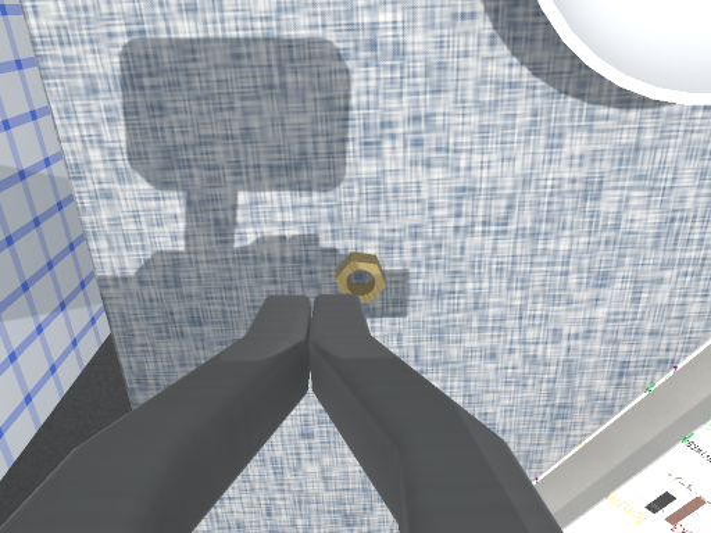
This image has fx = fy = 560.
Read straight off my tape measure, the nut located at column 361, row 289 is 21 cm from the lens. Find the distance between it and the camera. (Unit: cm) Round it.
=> 21 cm
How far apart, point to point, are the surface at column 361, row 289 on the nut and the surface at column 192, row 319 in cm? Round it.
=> 7 cm
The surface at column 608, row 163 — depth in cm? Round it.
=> 19 cm
